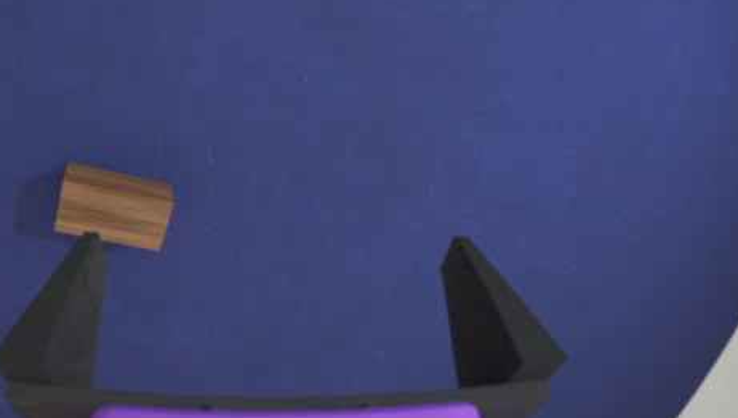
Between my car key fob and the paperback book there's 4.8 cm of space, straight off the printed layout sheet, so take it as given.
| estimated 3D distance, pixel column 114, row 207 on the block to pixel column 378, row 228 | 17.4 cm |
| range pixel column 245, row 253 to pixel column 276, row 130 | 8.2 cm |
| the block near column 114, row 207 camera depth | 23.8 cm |
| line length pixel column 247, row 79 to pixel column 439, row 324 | 26.4 cm |
